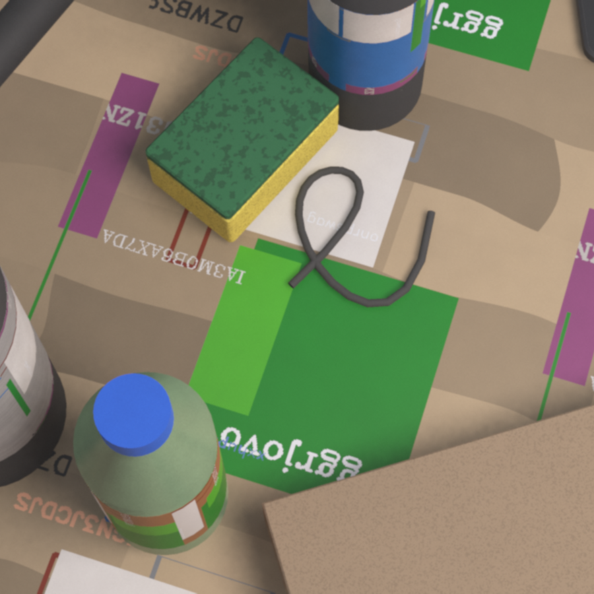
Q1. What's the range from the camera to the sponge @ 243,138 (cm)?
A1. 74.2 cm.

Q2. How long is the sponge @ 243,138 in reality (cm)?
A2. 9.1 cm.

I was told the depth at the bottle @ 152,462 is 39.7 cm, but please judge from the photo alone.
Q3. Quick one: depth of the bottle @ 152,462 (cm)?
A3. 59.8 cm.

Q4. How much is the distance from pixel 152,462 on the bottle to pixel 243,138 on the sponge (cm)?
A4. 20.5 cm.

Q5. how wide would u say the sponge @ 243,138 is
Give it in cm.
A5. 6.3 cm.

